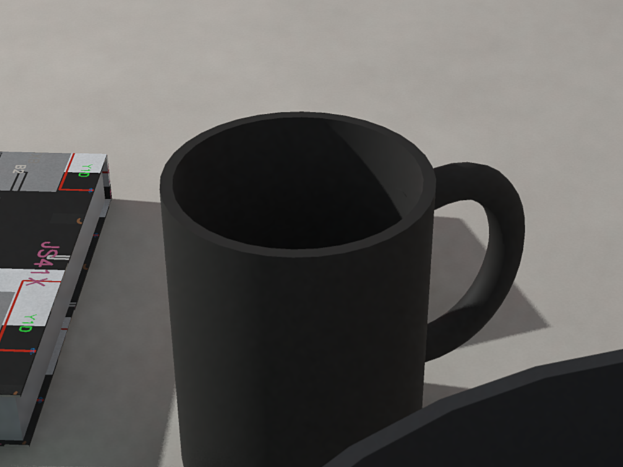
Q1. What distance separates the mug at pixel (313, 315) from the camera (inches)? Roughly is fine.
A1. approximately 11 in

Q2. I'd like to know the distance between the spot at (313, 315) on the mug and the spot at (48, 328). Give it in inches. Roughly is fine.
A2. approximately 5 in

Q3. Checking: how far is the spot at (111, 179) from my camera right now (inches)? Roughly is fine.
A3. approximately 18 in

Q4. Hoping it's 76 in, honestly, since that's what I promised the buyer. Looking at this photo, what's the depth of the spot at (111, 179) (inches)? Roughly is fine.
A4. approximately 18 in

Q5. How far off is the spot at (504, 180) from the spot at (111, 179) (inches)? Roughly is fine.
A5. approximately 7 in

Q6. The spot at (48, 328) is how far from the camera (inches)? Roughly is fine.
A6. approximately 15 in

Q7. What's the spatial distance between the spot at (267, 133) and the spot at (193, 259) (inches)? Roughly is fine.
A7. approximately 2 in

